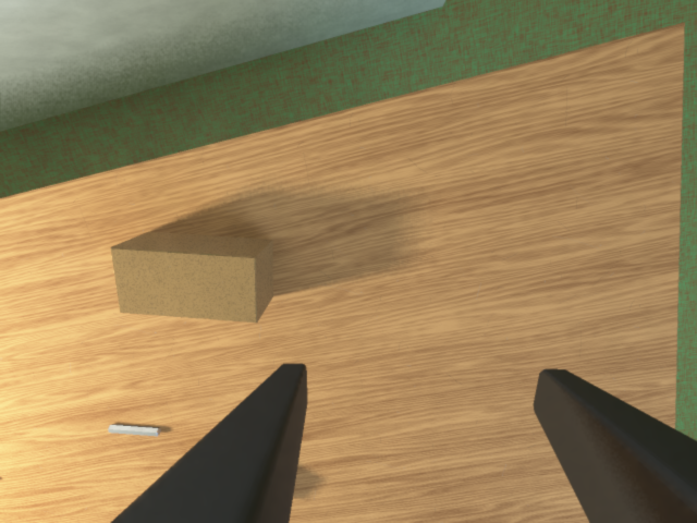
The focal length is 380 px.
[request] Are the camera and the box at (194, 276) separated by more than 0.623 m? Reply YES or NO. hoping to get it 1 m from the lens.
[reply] NO.
